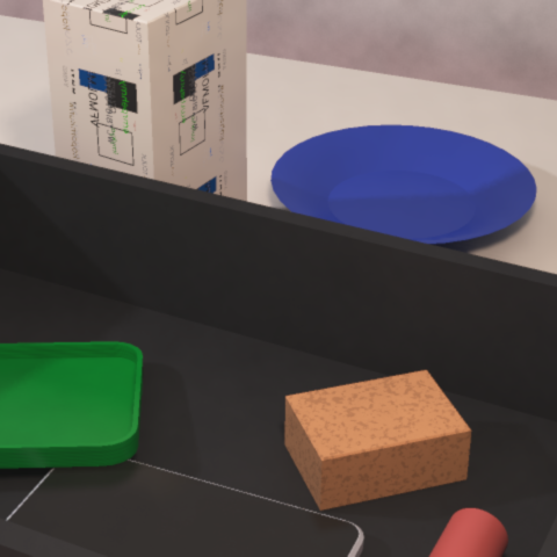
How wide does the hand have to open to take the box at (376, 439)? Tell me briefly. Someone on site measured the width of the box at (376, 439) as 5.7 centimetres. 5.7 centimetres, as you mentioned.
